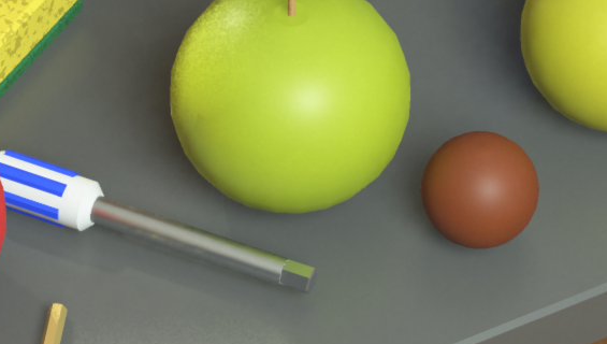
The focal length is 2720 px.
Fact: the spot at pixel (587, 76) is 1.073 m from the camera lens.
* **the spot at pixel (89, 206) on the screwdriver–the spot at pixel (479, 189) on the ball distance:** 0.153 m.
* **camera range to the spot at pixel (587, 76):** 1.073 m.
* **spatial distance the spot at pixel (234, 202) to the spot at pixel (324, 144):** 0.073 m.
